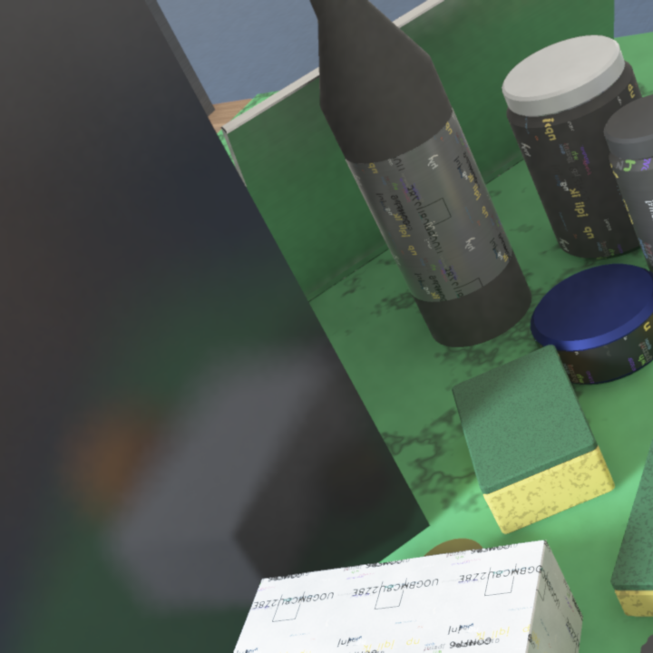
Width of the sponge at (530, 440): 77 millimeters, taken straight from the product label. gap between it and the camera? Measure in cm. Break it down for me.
Physical span ≈ 7.7 cm (as stated)
Edge pixels: (472, 463), (584, 416)
Apparent span = √((584 - 472)² + (463 - 416)²) = 121 px
Focal length ≈ 1280 px
Depth = focal length × physical span / apparent span = 1280 × 7.7 / 121 = 81.5 cm
